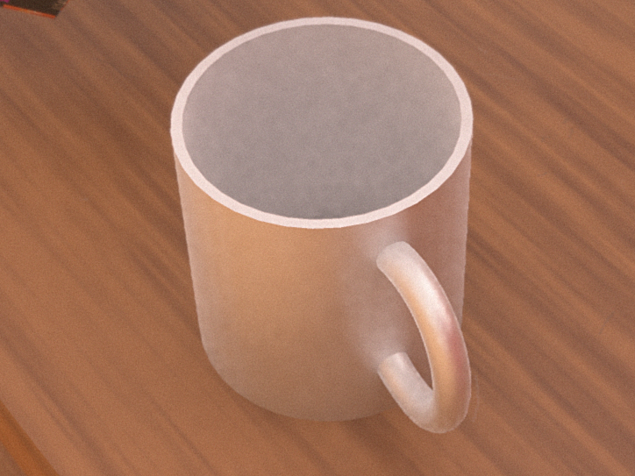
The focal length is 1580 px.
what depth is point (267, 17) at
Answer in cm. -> 58.1
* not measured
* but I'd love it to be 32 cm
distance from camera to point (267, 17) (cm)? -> 58.1
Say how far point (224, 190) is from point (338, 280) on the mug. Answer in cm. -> 7.7
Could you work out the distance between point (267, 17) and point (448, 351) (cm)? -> 22.1
